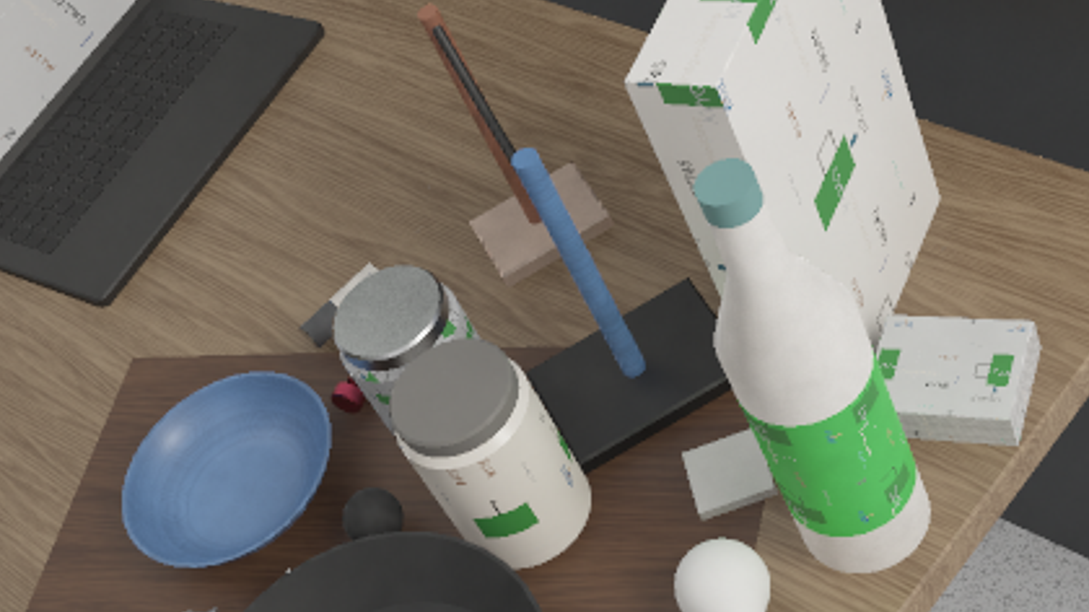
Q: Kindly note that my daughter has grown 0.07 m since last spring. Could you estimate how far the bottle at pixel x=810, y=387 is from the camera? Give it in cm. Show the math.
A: Real size ≈ 7.2 cm
Opposite edges: (737, 393), (867, 334)
Size in pixels = √((867 - 737)² + (393 - 334)²) = 143 px
Focal length ≈ 1940 px
Depth = focal length · real size / size in pixels = 1940 · 7.2 / 143 = 97.7 cm
